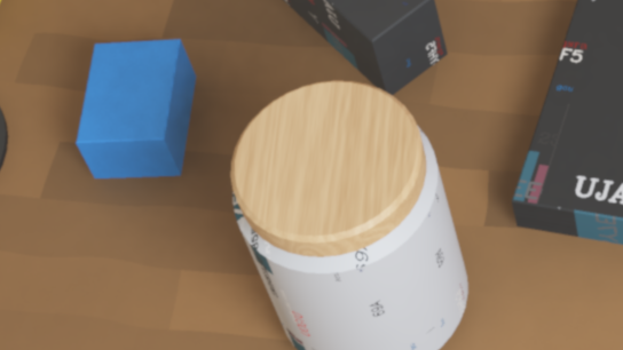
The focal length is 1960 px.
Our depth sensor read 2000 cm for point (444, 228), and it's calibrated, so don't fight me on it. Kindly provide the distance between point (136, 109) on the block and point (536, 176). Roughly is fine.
19 cm
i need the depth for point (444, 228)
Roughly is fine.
I think there's been a mix-up: it looks like 82 cm, not 2000 cm.
